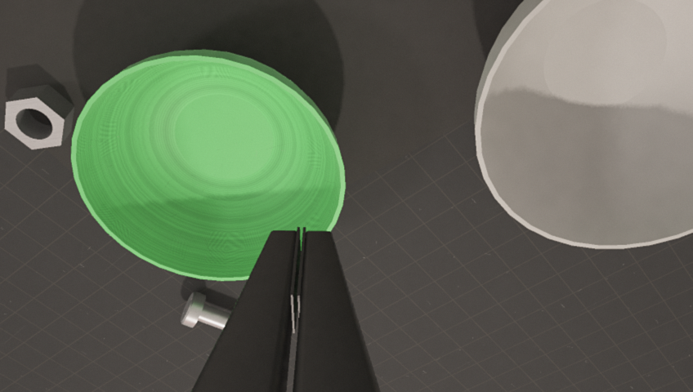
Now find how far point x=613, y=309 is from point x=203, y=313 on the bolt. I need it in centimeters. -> 37.1
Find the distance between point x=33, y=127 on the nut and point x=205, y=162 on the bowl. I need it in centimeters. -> 12.4
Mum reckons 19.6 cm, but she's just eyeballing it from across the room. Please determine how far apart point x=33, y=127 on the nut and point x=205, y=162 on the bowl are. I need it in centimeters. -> 12.4
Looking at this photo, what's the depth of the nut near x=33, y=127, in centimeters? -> 44.9
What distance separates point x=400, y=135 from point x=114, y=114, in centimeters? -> 20.1
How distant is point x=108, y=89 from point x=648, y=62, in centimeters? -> 35.6
